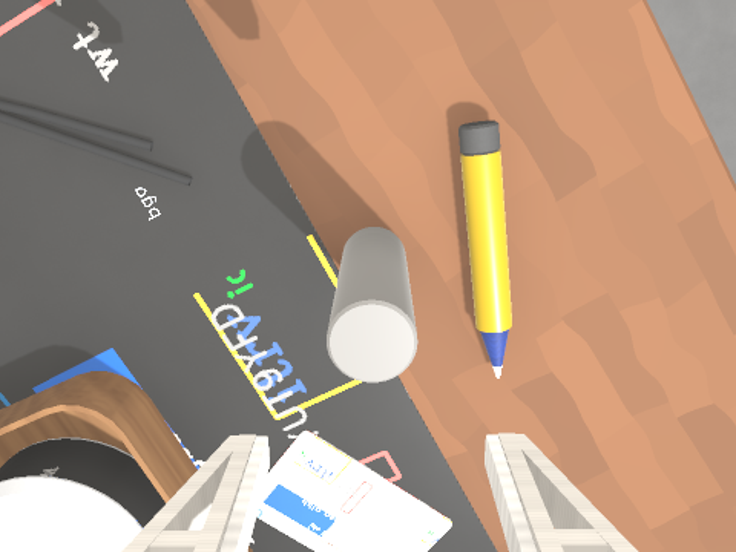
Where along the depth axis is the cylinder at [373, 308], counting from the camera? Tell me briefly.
The depth is 6.3 inches.

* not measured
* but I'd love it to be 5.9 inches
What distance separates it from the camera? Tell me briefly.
The camera is 6.3 inches from the cylinder at [373, 308].

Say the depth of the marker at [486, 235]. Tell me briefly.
Close to 8.7 inches.

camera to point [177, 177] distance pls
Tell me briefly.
Somewhere near 8.9 inches.

